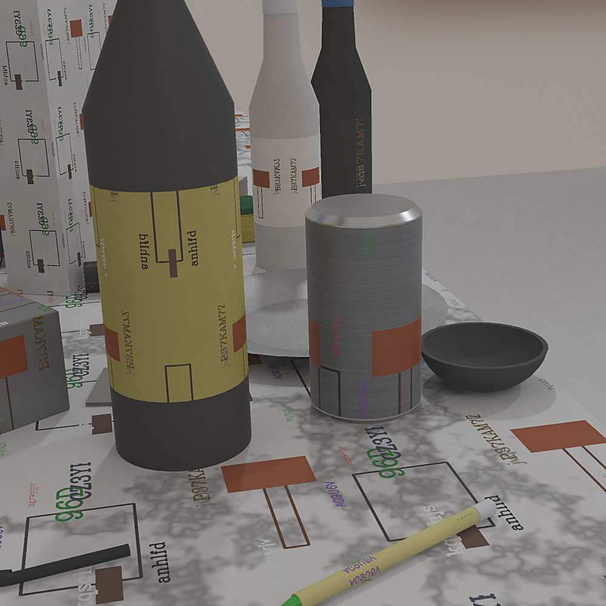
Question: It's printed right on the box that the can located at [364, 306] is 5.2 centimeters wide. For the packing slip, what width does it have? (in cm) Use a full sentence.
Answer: The span of the can located at [364, 306] from edge to edge is 5.2 centimetres.

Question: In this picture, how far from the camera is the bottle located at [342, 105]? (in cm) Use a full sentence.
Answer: Relative to the camera, the bottle located at [342, 105] sits at a depth of 73.1 centimetres.

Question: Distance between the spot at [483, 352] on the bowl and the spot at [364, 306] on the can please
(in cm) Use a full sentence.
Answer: The Euclidean distance from the spot at [483, 352] on the bowl to the spot at [364, 306] on the can measures 11 centimetres.

